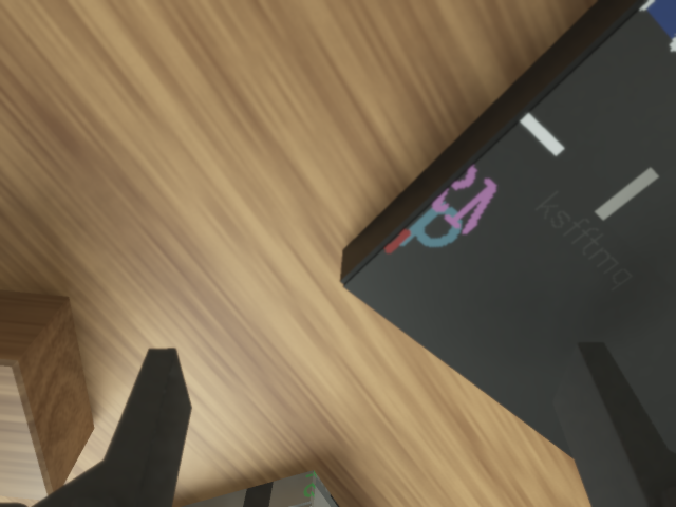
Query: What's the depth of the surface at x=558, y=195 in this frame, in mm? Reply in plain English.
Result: The camera sees the surface at x=558, y=195 at a depth of 108 mm.
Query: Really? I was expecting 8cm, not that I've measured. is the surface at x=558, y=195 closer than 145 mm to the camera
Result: yep
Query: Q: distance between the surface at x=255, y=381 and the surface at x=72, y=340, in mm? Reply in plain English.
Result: In the real scene, the surface at x=255, y=381 and the surface at x=72, y=340 are separated by 49 mm, point to point.
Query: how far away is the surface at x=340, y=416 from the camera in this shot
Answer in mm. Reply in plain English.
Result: Seen from the camera, the surface at x=340, y=416 lies at a depth of 162 mm.
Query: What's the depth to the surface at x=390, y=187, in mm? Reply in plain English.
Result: The surface at x=390, y=187 sits 125 mm from the camera.
